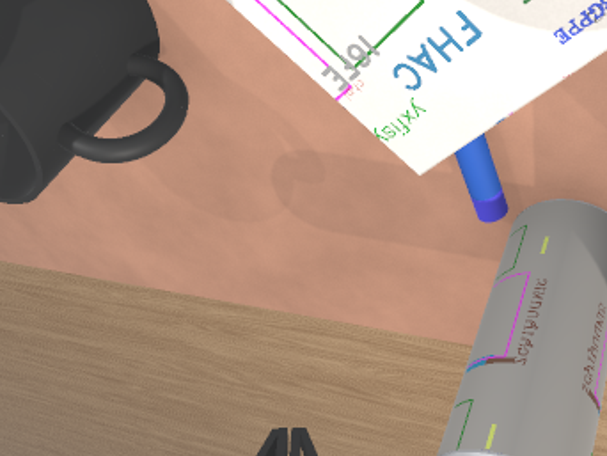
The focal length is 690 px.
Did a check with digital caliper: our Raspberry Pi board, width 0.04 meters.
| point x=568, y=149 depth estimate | 0.28 meters. |
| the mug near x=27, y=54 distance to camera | 0.27 meters. |
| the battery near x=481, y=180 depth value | 0.29 meters. |
